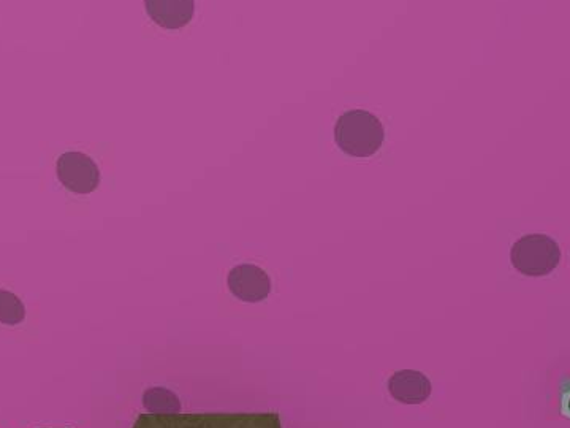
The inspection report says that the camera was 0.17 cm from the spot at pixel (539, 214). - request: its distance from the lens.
I think there's been a mix-up: it looks like 0.175 meters, not 0.17 cm.
